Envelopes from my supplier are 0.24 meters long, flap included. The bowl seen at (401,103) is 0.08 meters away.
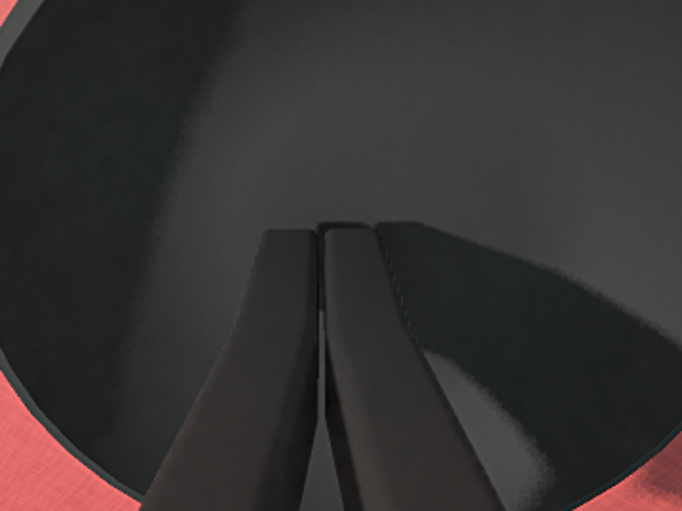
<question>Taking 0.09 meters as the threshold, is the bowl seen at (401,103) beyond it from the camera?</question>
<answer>no</answer>
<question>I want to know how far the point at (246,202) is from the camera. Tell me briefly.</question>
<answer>The camera is 0.09 meters from the point at (246,202).</answer>
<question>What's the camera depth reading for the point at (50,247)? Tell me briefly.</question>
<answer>Depth: 0.08 meters.</answer>
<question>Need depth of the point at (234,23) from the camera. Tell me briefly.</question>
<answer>Depth: 0.07 meters.</answer>
